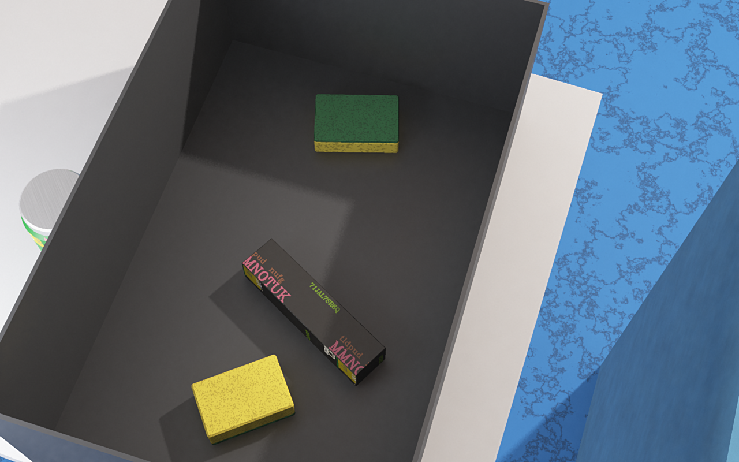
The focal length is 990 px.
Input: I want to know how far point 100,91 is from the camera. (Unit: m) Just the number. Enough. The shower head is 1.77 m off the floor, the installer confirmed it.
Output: 1.3
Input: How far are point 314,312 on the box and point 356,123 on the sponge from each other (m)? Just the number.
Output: 0.26
